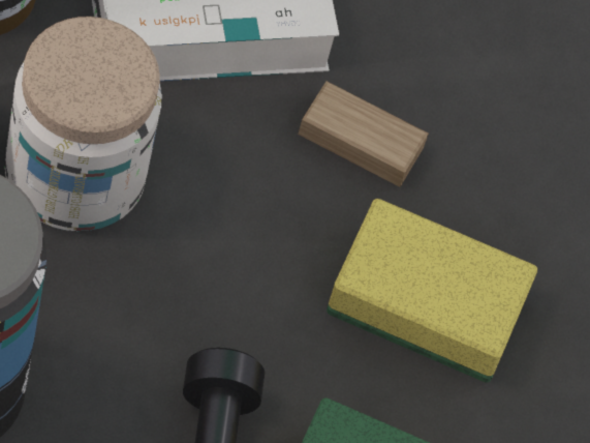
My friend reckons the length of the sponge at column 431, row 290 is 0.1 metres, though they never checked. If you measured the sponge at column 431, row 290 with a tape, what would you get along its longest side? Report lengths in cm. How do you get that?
Distance ≈ 156.8 cm
Opposite edges: (348, 254), (513, 325)
Span in pixels = √((513 - 348)² + (325 - 254)²) = 180 px
Focal length ≈ 3210 px
Physical span = distance · span in pixels / focal length = 156.8 · 180 / 3210 = 8.8 cm
